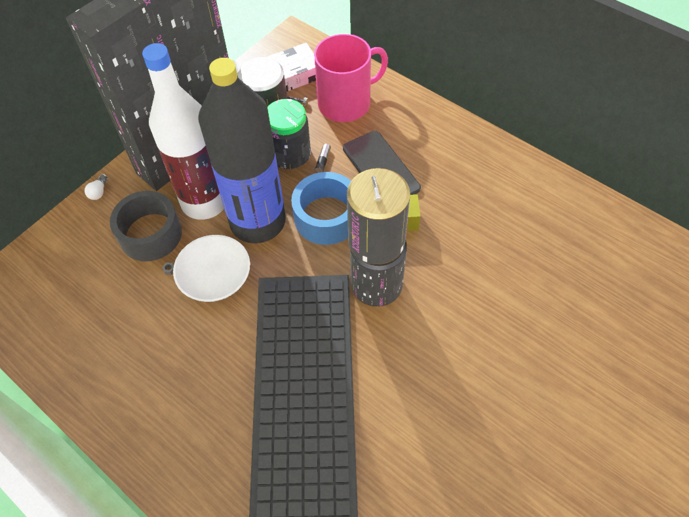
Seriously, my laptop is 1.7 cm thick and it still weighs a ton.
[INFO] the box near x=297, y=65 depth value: 117 cm.
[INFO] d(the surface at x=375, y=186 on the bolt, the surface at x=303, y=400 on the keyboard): 30 cm.
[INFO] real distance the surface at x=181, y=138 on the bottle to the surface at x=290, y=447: 42 cm.
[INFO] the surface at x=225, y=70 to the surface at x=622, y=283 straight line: 62 cm.
